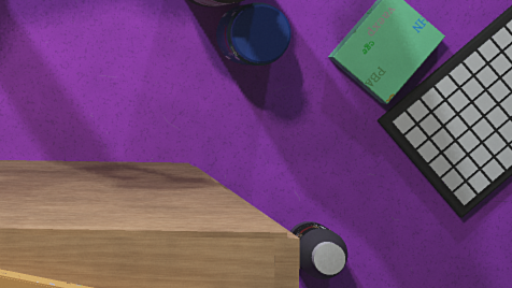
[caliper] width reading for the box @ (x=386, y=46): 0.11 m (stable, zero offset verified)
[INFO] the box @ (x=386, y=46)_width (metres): 0.11
